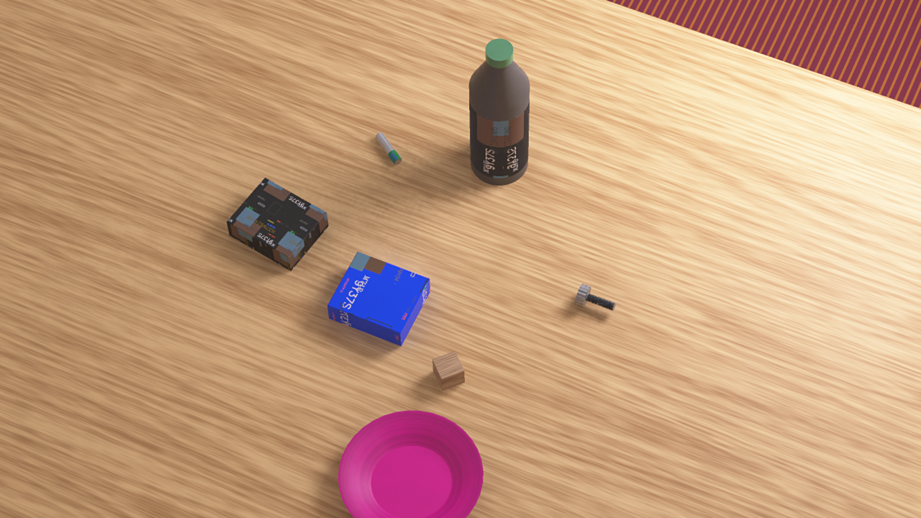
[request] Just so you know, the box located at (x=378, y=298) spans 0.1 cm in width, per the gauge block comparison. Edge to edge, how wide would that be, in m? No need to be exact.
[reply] About 0.1 meters, going by the photo. Is 0.1 cm a typo?
